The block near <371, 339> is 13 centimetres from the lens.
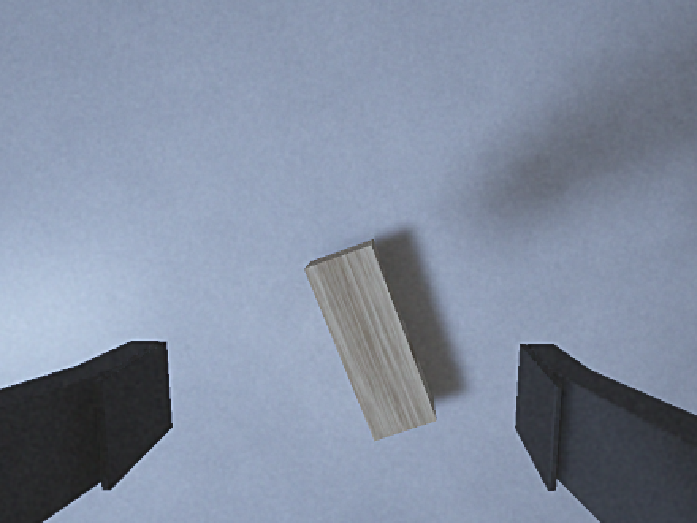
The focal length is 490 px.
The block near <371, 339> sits 13 centimetres from the camera.
